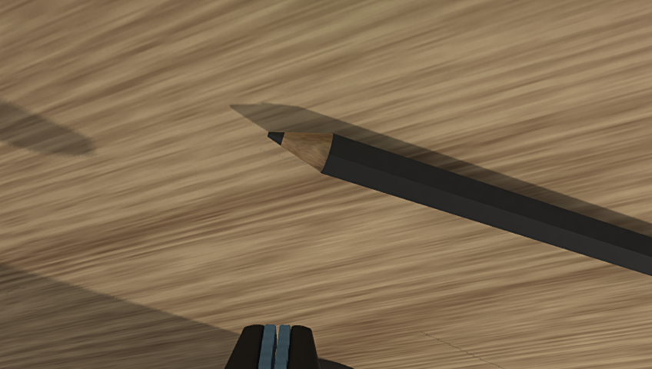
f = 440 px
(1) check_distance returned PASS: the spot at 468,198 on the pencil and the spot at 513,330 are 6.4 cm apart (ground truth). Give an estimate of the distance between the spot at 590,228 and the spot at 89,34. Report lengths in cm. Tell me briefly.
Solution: Straight line: 11.6 cm.
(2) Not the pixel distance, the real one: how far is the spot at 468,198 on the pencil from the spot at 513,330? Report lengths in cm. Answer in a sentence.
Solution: It comes to 6.4 cm.
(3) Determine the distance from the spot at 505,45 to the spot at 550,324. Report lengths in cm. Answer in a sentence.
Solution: It comes to 9 cm.
